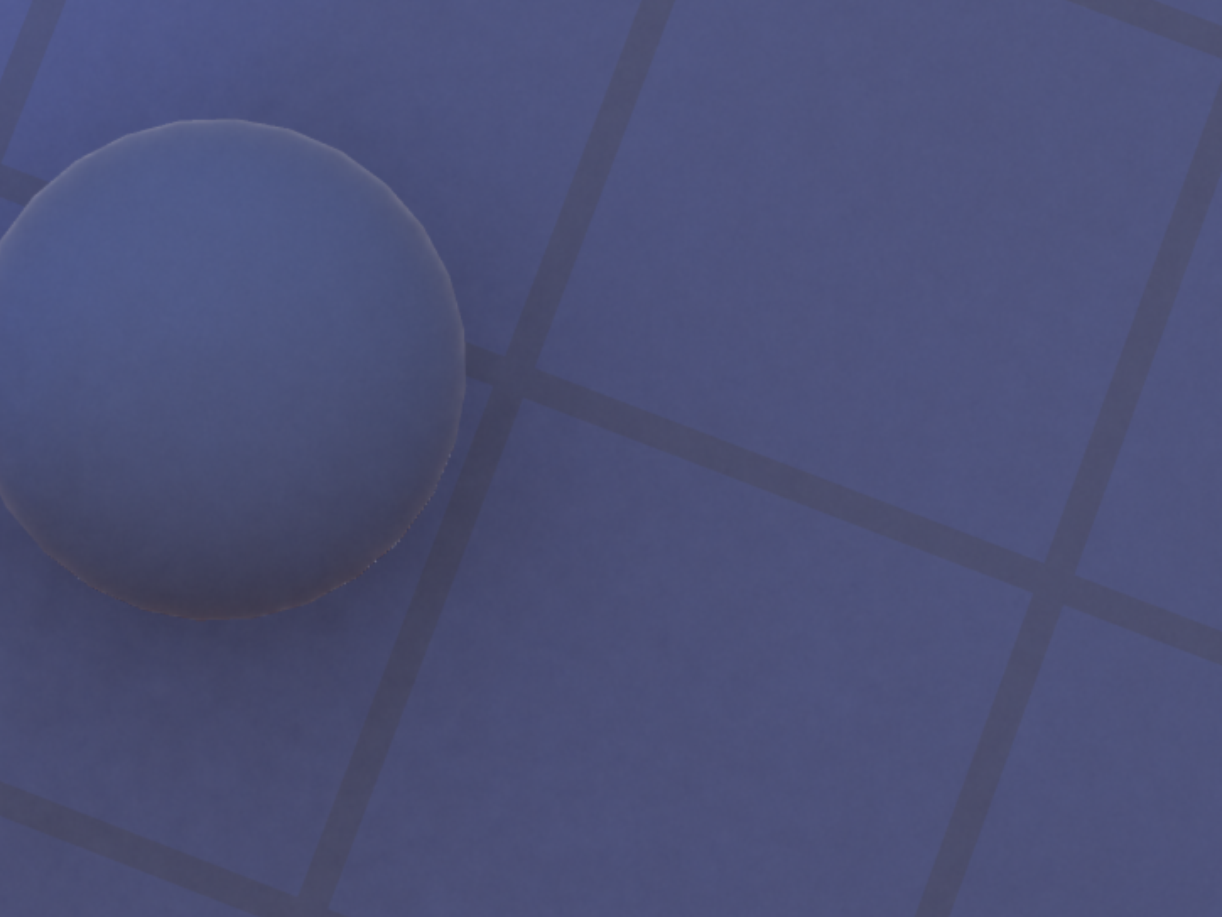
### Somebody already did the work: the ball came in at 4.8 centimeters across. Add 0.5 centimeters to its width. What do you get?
5.3 centimeters

